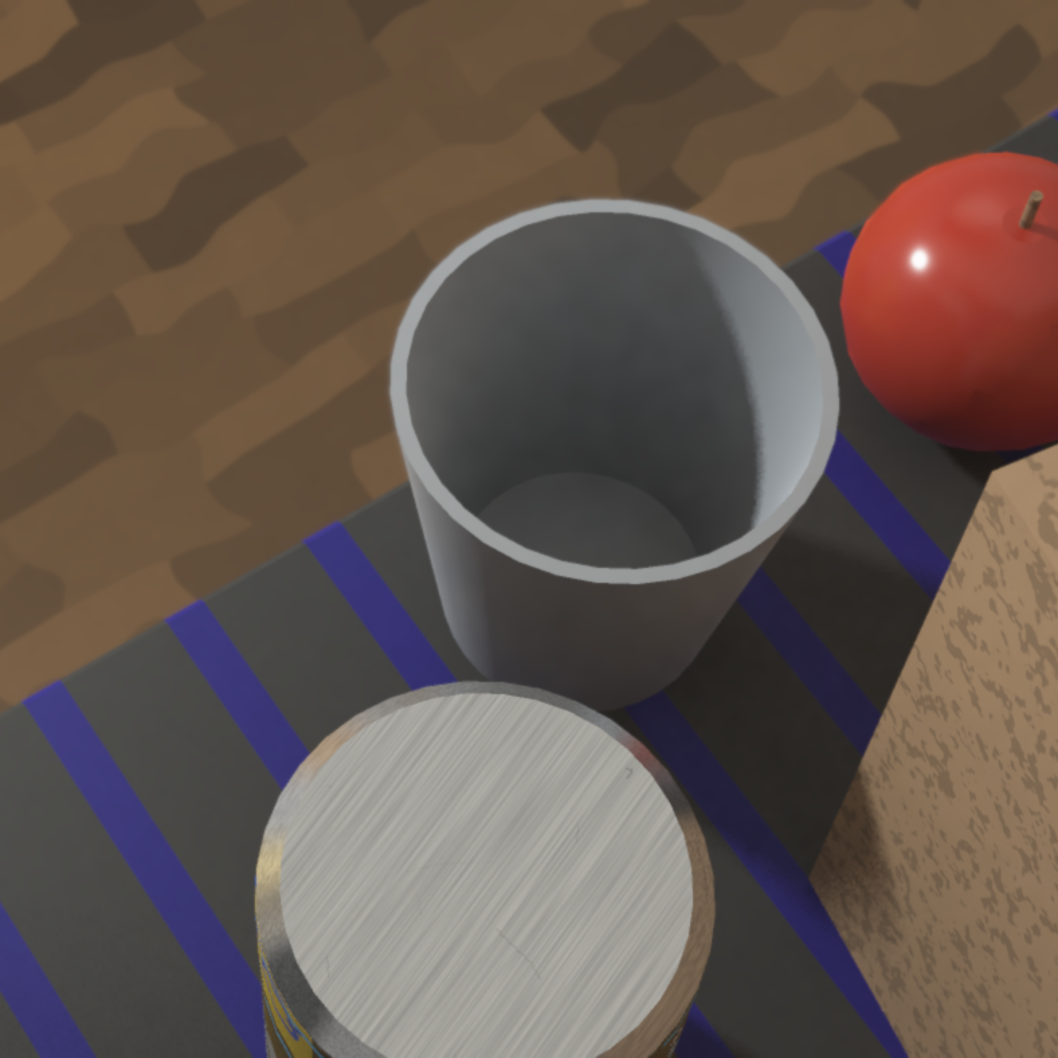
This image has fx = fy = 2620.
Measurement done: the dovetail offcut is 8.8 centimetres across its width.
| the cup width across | 8 centimetres |
